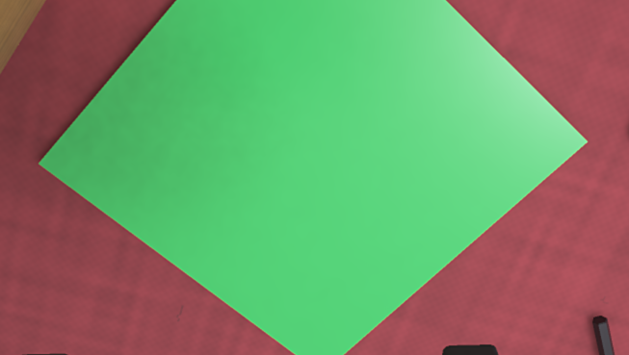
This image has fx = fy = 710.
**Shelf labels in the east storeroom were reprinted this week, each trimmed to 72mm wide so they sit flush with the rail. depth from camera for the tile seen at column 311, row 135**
194mm

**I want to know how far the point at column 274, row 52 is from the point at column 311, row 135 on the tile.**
25mm

